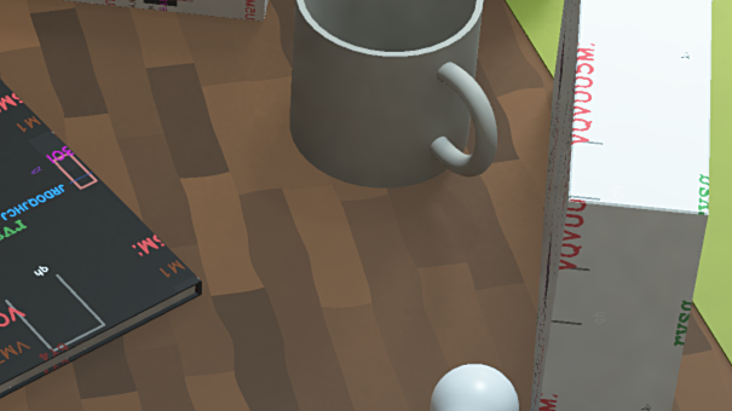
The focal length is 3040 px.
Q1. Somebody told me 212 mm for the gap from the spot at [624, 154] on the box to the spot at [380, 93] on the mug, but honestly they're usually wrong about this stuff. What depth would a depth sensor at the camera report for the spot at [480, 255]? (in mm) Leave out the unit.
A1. 1396

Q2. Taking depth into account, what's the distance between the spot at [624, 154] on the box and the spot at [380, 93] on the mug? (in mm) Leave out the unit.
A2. 235

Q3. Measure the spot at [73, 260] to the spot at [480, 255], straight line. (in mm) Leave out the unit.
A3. 187

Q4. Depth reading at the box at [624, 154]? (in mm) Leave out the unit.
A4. 1168

